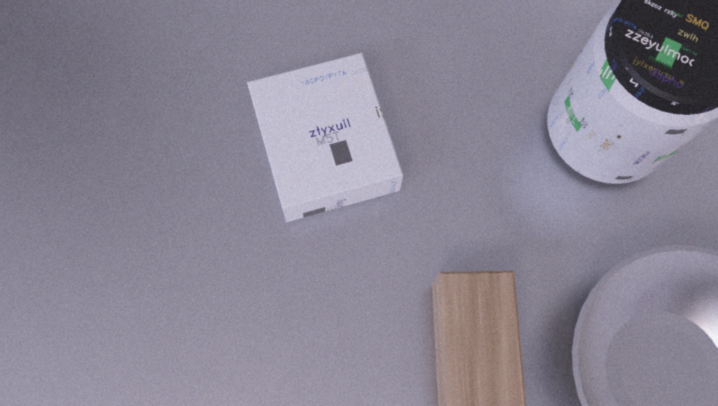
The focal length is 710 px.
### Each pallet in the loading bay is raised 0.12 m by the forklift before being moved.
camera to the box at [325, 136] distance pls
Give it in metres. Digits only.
0.407

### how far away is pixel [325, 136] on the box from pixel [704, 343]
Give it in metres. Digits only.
0.243

